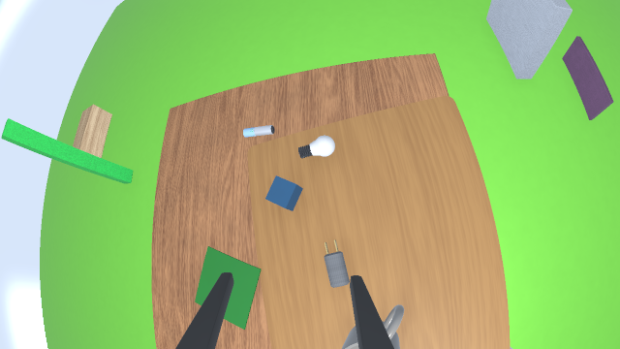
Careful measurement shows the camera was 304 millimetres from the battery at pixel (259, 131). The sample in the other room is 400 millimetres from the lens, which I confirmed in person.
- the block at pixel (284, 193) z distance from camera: 260 millimetres.
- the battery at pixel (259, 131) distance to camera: 304 millimetres.
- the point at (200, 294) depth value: 278 millimetres.
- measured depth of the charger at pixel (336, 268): 232 millimetres.
